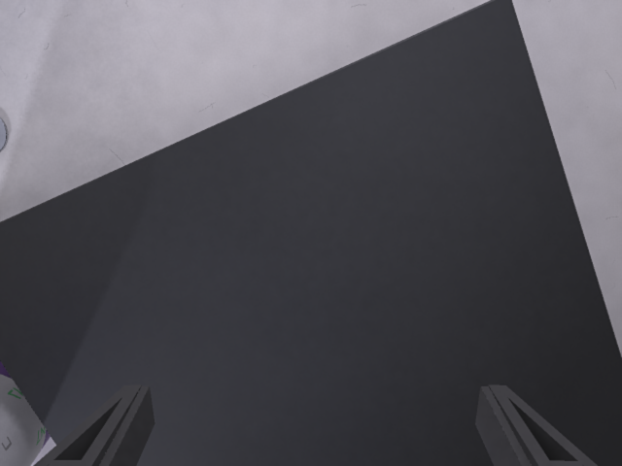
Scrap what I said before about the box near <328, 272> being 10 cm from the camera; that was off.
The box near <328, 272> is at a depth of 21 cm.
